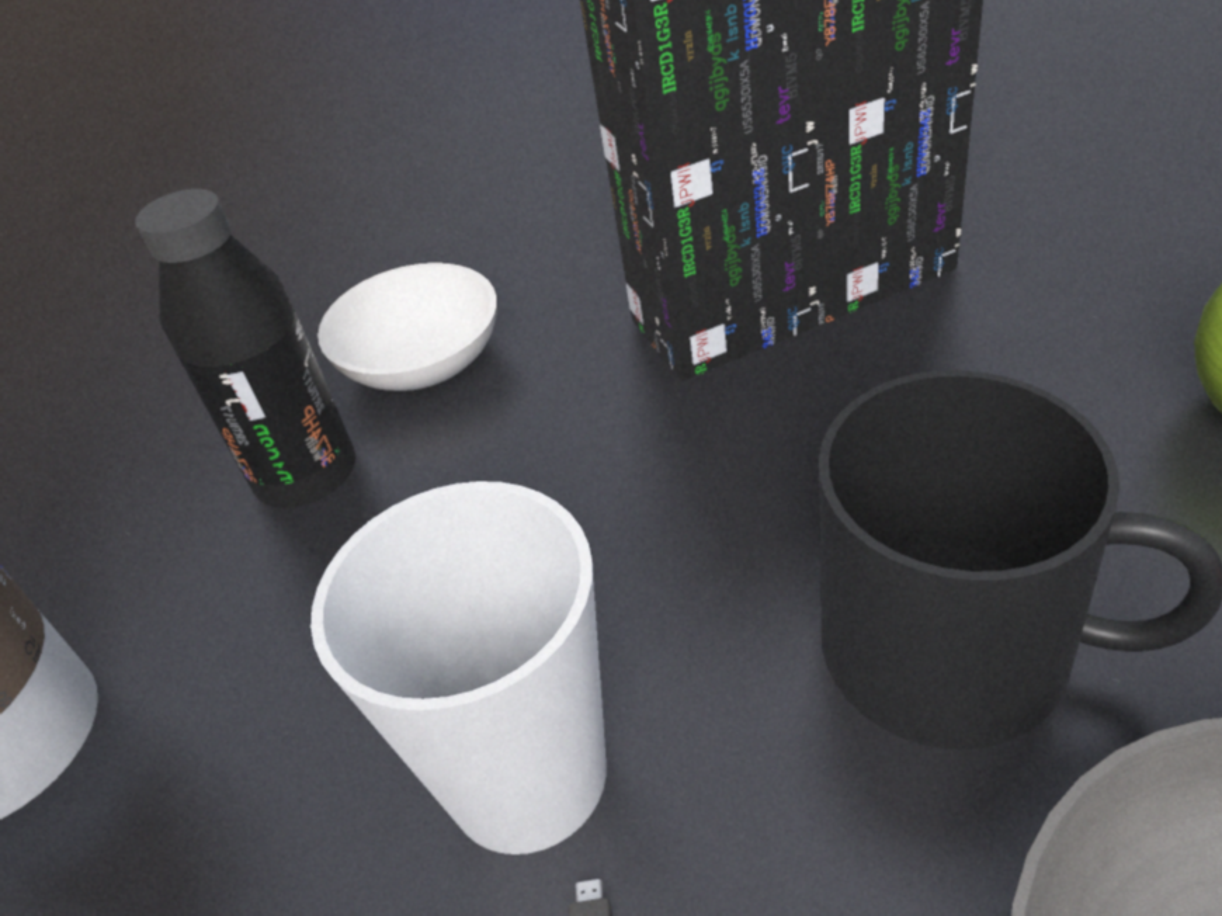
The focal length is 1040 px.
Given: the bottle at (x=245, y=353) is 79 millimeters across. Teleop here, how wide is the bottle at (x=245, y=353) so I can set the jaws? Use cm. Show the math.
Real size ≈ 7.9 cm (as stated)
No estimate is needed, so the answer is 7.9 cm.
